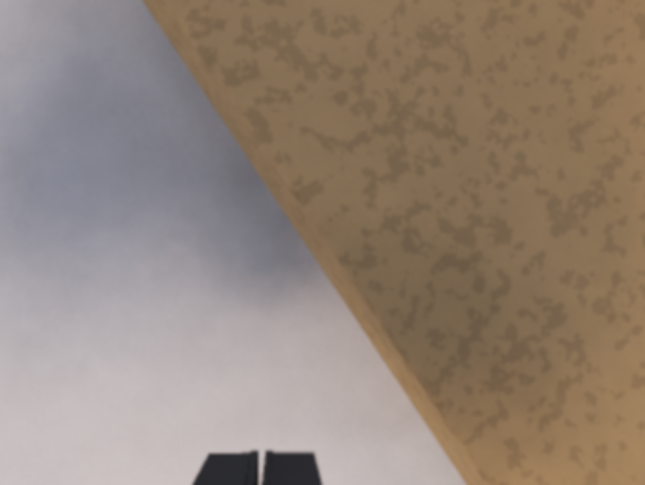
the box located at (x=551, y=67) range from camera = 149 mm
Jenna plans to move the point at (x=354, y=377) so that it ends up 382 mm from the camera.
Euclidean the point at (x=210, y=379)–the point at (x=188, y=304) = 17 mm
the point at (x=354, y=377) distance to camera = 189 mm
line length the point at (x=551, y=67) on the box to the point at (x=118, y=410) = 112 mm
